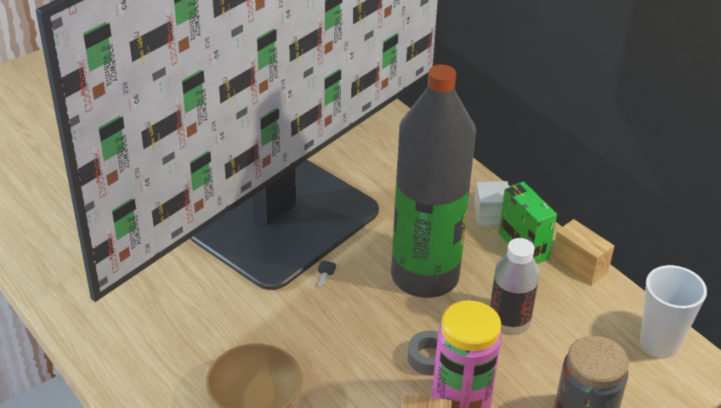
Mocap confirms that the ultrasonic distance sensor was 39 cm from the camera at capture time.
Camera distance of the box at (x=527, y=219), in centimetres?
approx. 144.4 cm
